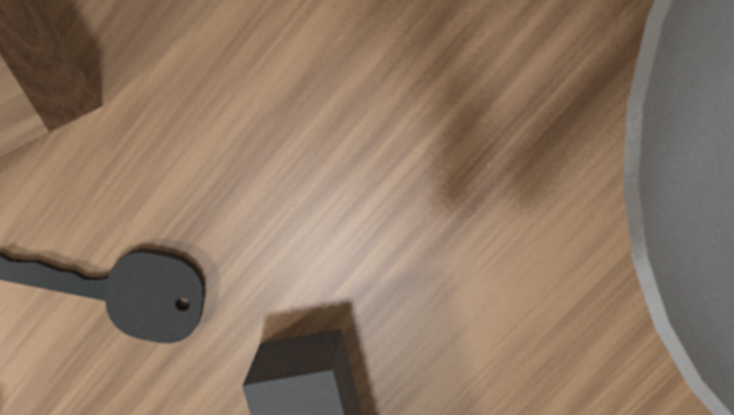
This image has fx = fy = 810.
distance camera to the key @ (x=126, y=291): 216 mm
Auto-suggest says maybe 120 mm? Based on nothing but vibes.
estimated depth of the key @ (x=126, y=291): 216 mm
